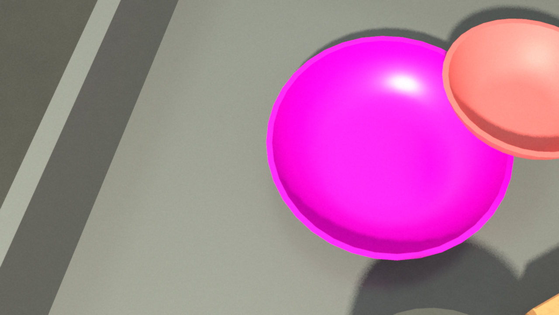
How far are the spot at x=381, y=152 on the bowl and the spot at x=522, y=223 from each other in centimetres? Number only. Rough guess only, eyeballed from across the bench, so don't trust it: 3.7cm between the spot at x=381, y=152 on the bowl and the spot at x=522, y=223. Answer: 8.2
